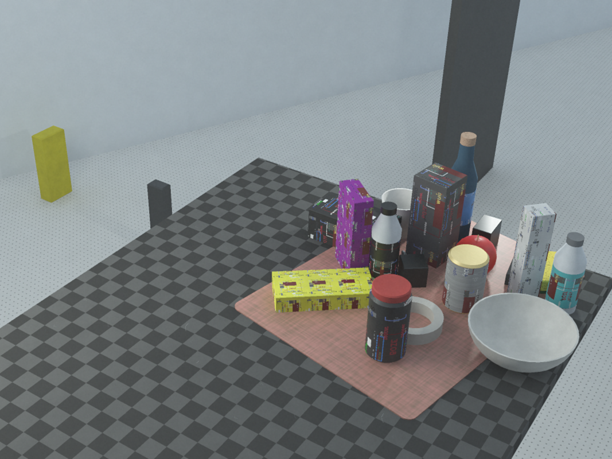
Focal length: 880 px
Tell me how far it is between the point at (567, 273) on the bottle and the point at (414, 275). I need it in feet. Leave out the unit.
1
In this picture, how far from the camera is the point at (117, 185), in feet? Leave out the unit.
12
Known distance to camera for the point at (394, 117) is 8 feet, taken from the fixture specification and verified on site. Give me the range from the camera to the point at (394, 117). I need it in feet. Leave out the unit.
8
